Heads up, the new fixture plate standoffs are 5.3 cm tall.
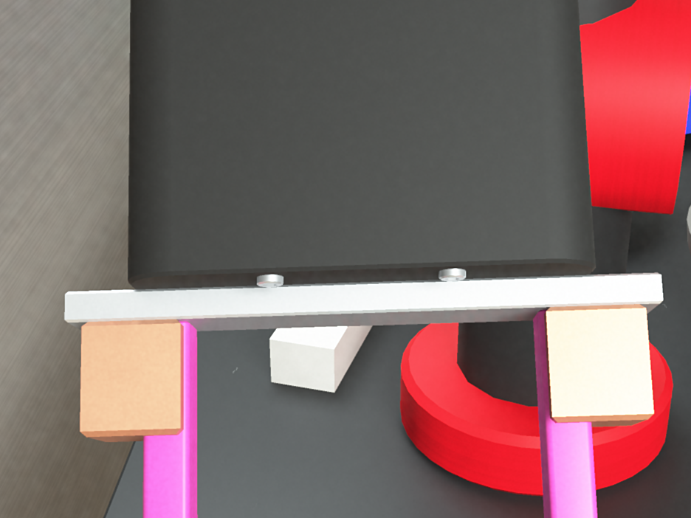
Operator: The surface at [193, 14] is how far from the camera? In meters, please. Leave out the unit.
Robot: 0.24
